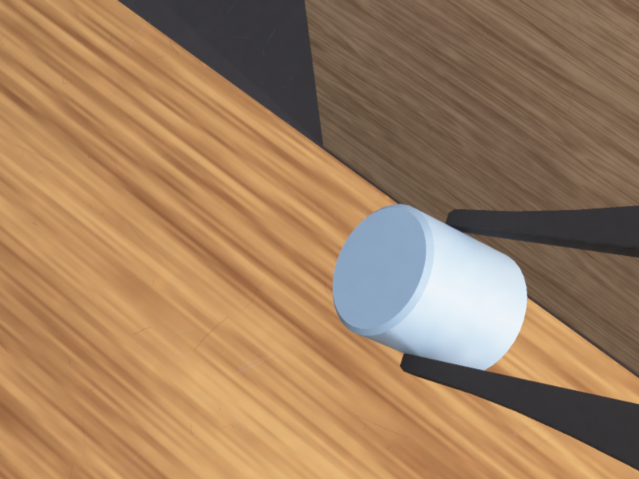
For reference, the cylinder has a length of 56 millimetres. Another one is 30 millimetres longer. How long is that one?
86 millimetres

